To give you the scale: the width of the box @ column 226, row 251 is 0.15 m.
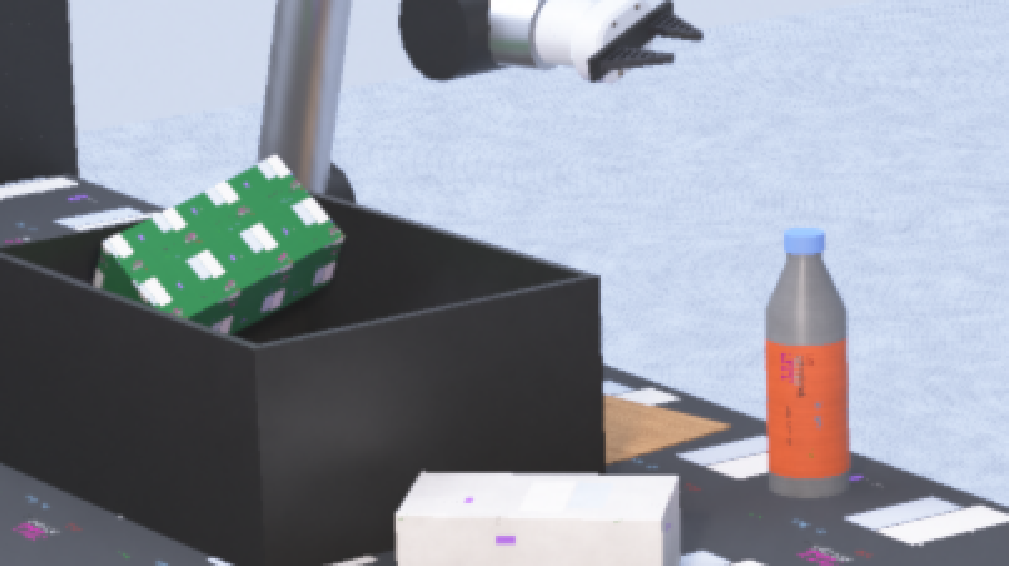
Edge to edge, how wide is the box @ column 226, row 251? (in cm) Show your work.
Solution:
Physical size ≈ 15.0 cm (as stated)
There's nothing to calculate: the width is 15.0 cm.
